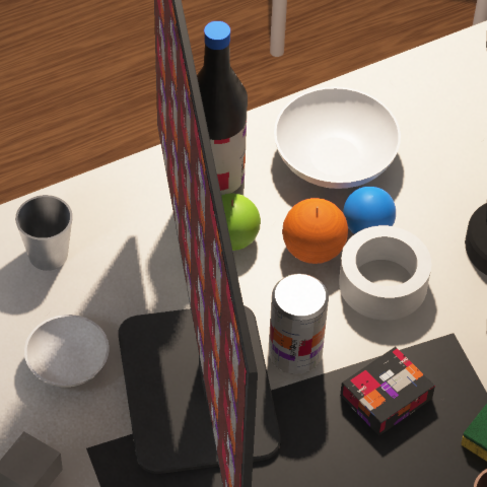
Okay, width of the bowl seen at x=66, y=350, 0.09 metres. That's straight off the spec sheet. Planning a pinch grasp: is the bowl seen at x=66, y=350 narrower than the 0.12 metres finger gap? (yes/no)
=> Yes
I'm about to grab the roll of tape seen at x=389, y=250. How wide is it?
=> ~0.1 metres
